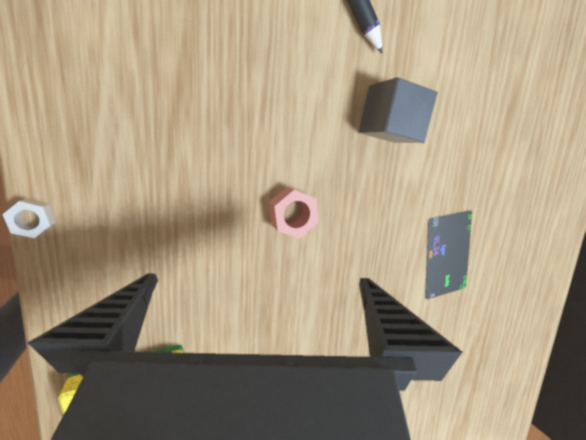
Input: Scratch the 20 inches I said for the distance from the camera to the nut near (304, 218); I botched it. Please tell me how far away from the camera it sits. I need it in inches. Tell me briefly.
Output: Estimated at 9 inches.
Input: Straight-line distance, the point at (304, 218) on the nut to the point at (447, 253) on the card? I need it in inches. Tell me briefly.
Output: 6 inches or so.
